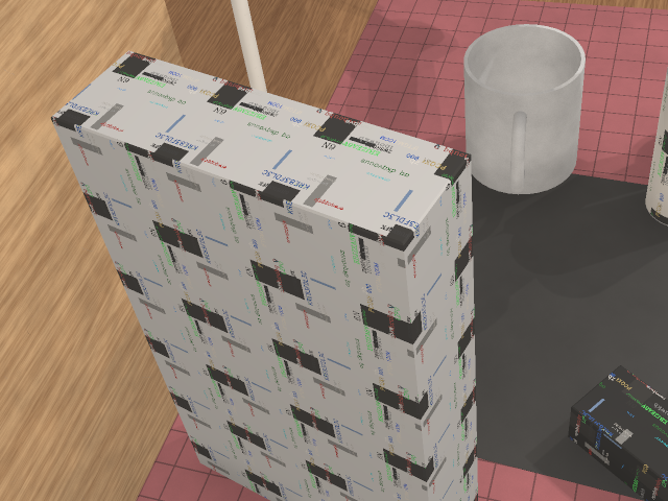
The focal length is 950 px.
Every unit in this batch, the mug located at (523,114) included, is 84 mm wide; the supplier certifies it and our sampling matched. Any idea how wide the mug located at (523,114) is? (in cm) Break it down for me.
Actual size = 8.4 cm (as stated)
Answer: 8.4 cm
